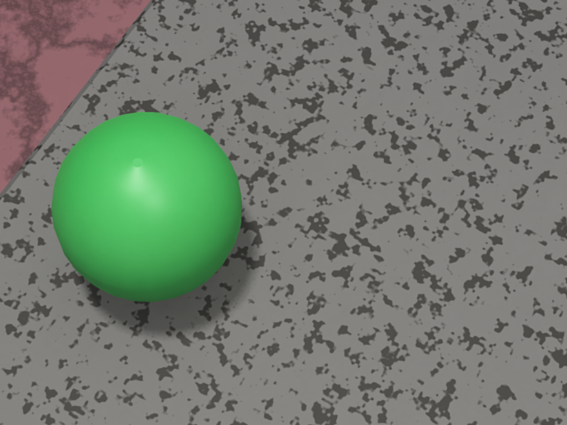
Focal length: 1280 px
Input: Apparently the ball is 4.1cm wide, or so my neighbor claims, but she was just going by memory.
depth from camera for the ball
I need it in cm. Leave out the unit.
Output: 25
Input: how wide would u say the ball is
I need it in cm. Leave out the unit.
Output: 3.9
